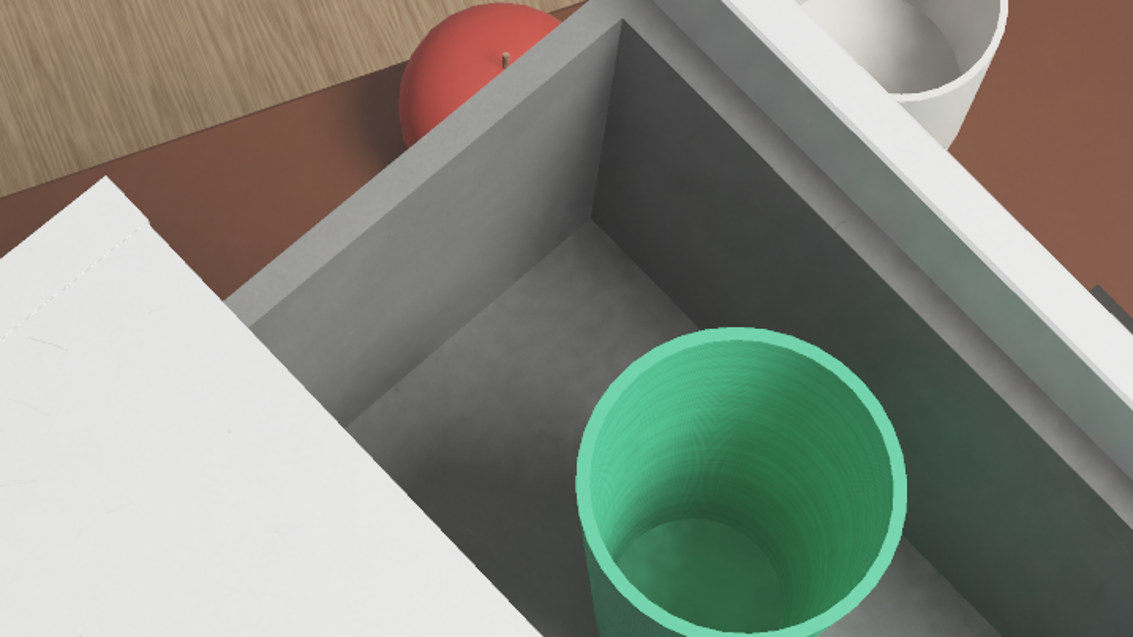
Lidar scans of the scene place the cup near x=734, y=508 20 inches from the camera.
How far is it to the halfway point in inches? 10
